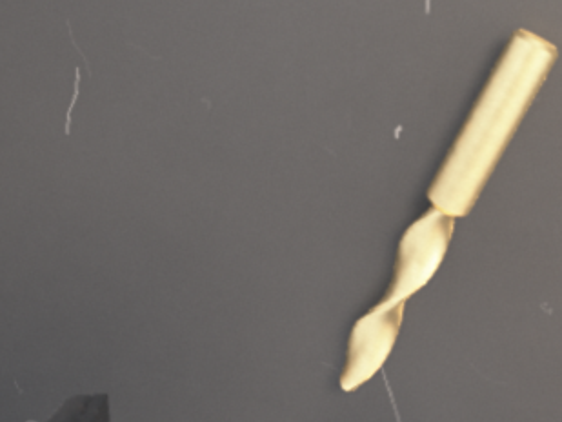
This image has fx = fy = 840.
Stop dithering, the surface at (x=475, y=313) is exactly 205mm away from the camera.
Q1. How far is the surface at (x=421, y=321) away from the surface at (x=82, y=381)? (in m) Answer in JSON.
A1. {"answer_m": 0.102}

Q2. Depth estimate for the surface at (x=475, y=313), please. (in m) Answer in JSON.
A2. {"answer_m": 0.205}

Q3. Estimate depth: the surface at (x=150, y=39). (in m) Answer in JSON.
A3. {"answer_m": 0.212}

